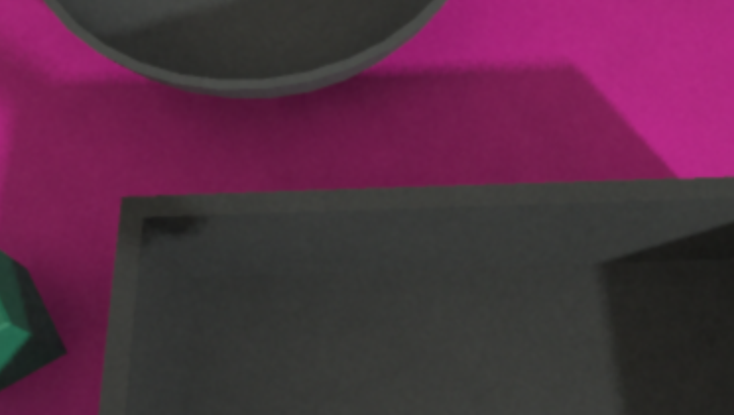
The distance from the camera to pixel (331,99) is 23.3cm.
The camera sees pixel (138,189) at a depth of 22cm.
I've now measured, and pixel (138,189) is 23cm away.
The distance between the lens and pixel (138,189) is 23cm.
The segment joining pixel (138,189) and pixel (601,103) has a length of 16cm.
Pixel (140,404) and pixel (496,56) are 16.7cm apart.
